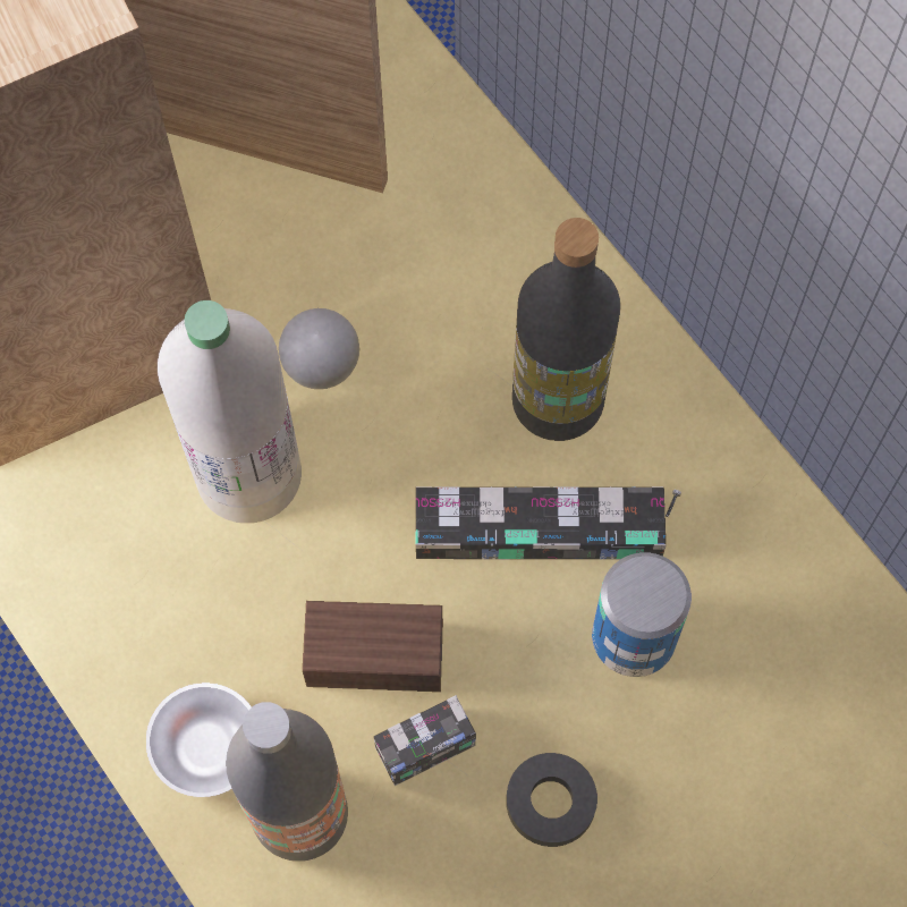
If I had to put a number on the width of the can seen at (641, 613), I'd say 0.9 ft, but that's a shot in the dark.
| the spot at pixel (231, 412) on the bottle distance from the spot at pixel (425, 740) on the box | 1 ft. |
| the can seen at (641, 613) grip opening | 0.2 ft. |
